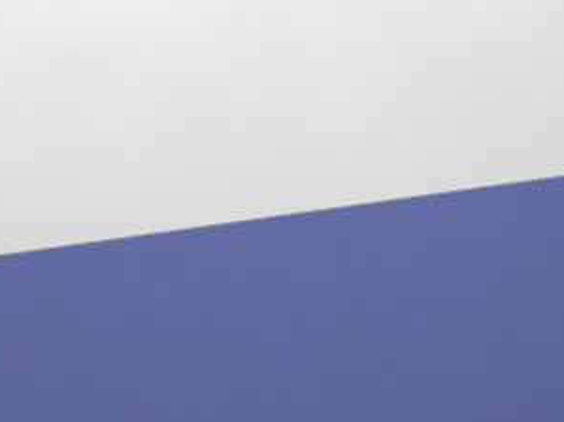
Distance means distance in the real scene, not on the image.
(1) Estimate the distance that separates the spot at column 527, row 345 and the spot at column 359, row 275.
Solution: 323 millimetres
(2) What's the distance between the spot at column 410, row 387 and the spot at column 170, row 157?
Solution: 1092 millimetres
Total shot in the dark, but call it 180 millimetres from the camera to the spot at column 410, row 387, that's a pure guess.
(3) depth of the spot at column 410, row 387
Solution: 1425 millimetres
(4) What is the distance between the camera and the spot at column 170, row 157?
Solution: 426 millimetres
